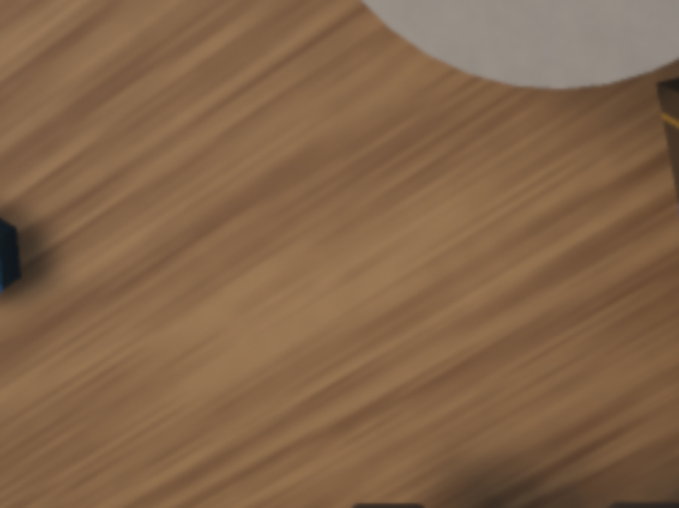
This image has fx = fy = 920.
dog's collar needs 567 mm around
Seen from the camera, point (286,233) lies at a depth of 131 mm.
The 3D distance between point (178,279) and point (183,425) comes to 23 mm.
